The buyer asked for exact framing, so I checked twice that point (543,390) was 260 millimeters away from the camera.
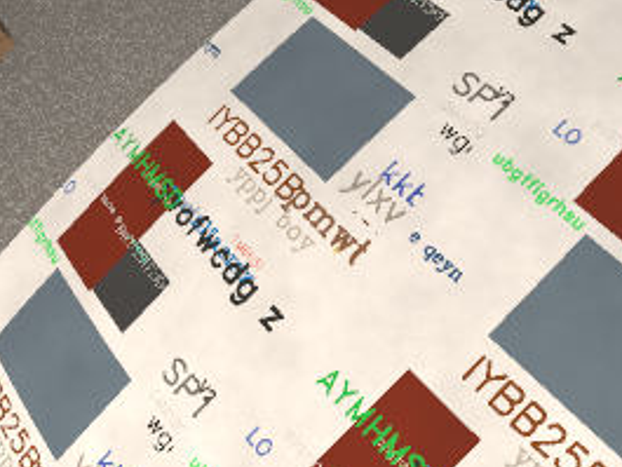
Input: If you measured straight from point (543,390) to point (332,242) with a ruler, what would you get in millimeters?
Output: 105 millimeters
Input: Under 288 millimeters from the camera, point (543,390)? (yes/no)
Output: yes
